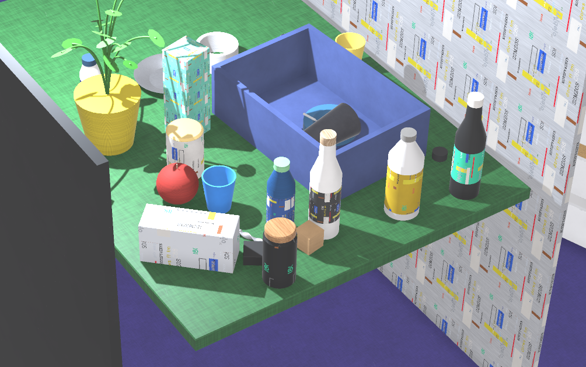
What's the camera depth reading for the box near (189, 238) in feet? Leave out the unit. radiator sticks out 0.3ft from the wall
9
